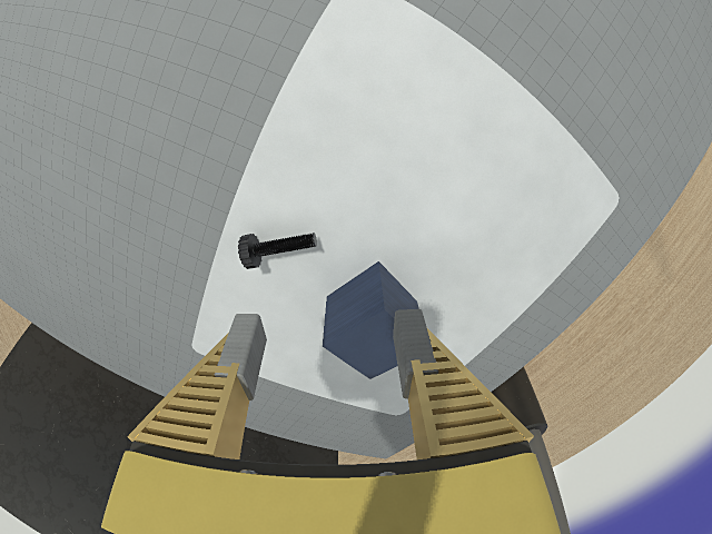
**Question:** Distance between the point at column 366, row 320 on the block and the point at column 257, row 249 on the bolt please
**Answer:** 8.7 centimetres

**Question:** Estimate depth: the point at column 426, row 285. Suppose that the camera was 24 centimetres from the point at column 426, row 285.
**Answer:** 24 centimetres

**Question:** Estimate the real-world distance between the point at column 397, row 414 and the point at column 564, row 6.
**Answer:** 43.1 centimetres

